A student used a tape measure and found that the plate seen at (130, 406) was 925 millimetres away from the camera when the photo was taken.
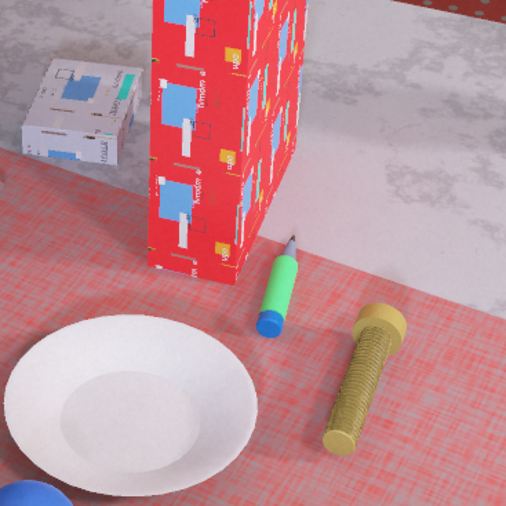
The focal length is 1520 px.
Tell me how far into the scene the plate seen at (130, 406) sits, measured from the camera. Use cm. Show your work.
Distance ~ 92.5 cm (your figure)
There's nothing to calculate: the depth is 92.5 cm.
